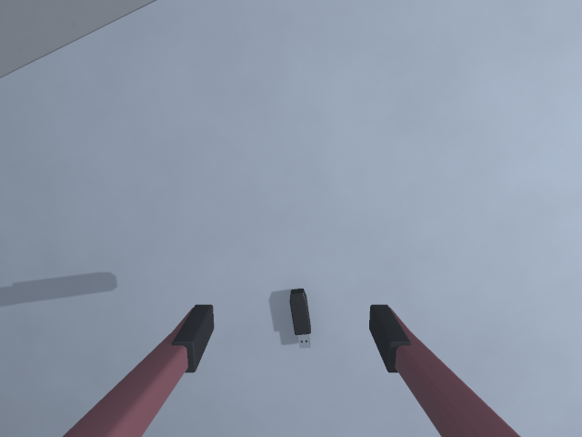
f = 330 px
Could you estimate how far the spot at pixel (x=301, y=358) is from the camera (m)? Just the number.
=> 0.258
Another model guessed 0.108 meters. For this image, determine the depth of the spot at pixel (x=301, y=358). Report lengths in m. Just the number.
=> 0.258
